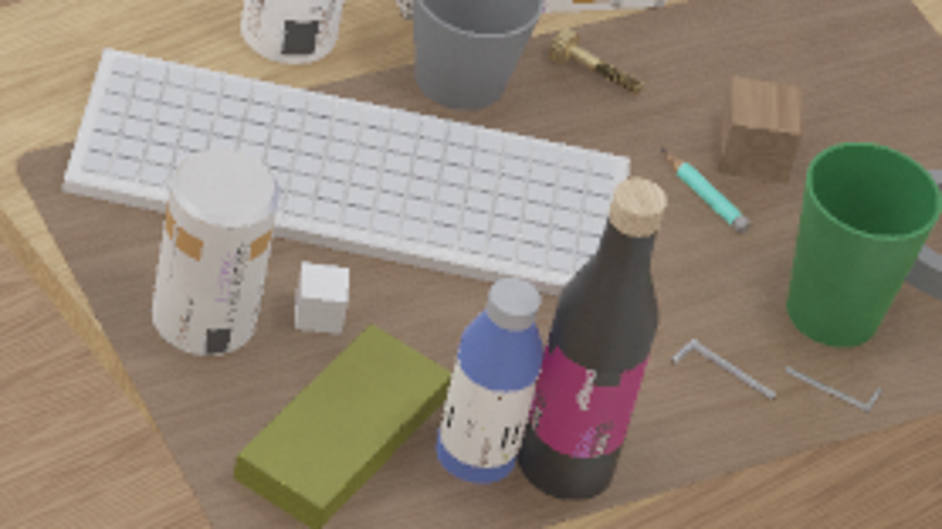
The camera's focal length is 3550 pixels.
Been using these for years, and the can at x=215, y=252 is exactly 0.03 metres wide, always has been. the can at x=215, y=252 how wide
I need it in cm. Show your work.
Actual size = 3.0 cm (your figure)
No estimate is needed, so the answer is 3.0 cm.
